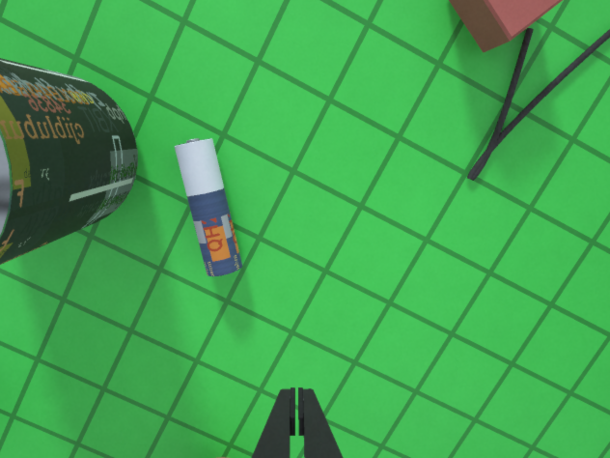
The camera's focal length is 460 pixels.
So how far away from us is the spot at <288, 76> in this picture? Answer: Approximately 22.3 centimeters.
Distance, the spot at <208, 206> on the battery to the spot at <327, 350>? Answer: Roughly 10.2 centimeters in a straight line.
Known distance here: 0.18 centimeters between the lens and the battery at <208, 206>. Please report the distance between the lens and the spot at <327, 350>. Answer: Roughly 25.2 centimeters from the viewpoint.
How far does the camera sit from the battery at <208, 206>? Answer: That 0.18 centimeters doesn't fit this picture. I'd estimate 21.7 centimeters.
